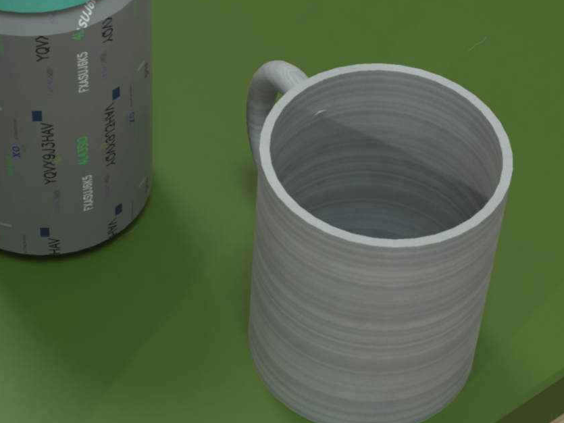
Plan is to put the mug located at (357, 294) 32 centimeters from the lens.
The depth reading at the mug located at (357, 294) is 55.7 centimeters.
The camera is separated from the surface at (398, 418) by 60.5 centimeters.
